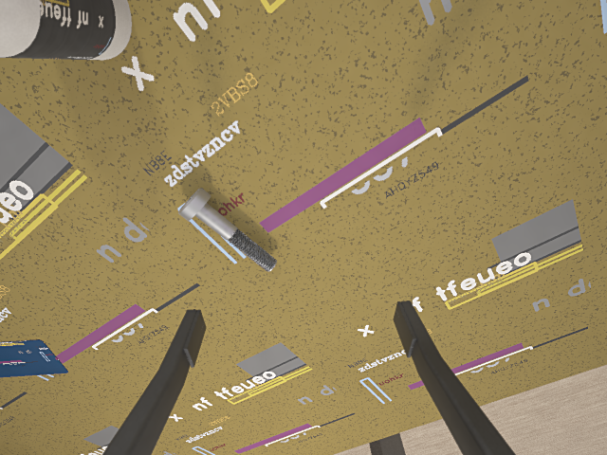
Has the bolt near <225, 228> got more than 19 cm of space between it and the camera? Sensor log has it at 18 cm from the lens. No
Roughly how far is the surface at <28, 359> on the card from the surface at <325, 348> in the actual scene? 29 cm
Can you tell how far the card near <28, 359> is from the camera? 27 cm
